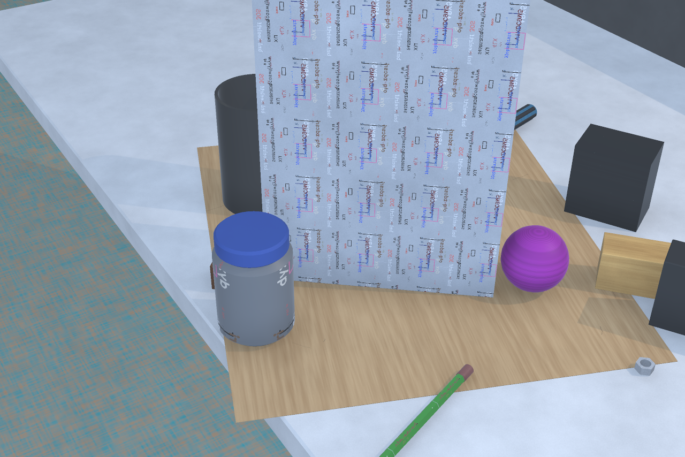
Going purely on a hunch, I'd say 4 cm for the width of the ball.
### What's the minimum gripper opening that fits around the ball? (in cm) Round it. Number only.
5

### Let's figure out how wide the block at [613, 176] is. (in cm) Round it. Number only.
8

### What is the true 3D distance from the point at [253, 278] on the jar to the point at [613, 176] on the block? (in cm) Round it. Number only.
36

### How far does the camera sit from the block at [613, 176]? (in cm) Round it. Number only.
87

